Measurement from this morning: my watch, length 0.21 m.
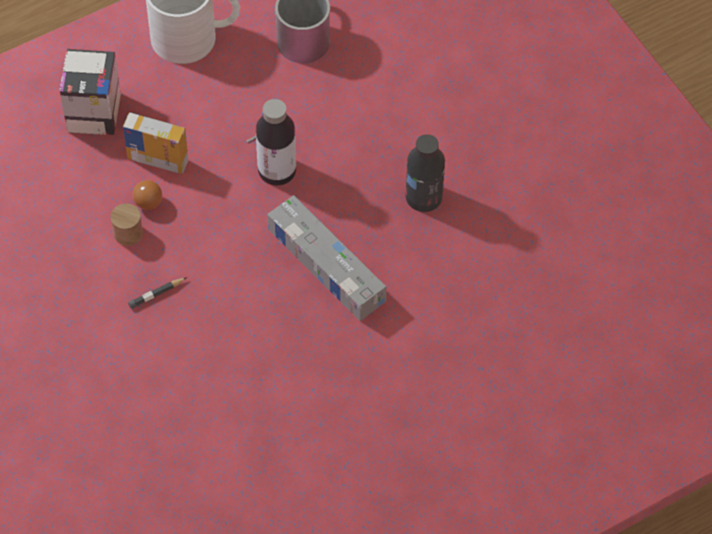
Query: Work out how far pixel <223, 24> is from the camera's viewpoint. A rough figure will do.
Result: 3.1 m
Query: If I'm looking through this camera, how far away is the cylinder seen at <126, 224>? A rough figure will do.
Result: 2.9 m
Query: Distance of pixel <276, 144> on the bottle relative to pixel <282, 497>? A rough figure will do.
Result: 0.5 m
